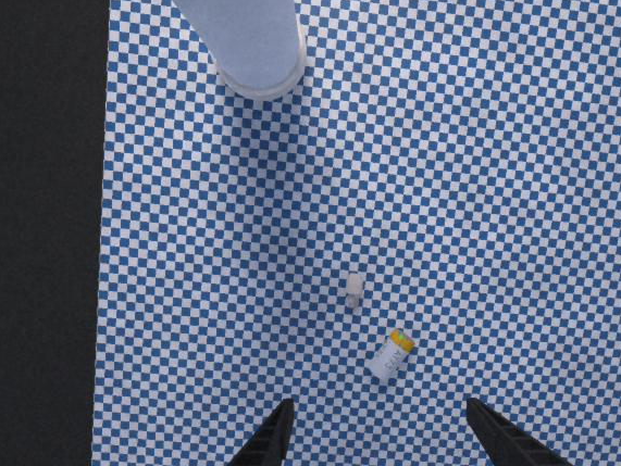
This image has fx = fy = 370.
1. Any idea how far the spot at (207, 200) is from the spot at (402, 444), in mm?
341 millimetres.
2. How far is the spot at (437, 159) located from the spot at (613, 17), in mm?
223 millimetres.
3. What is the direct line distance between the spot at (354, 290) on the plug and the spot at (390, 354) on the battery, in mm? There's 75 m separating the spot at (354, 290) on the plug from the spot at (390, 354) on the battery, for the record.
That 75 m doesn't fit this picture. I'd estimate 75 millimetres.
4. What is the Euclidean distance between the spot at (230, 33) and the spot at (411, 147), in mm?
205 millimetres.
